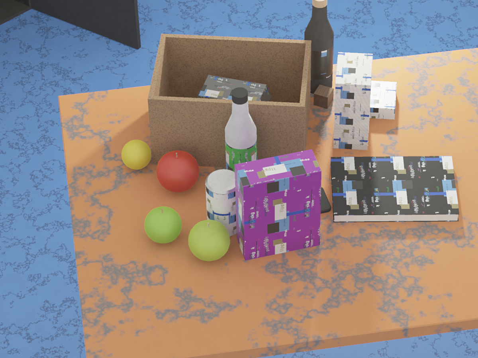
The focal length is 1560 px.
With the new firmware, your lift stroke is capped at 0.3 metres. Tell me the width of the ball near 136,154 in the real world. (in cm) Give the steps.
Distance ≈ 304.8 cm
Endpoints: (121, 154), (151, 154)
Span in the image = 151 - 121 = 30 px
Real span = distance × span in the image / focal length = 304.8 × 30 / 1560 = 5.9 cm
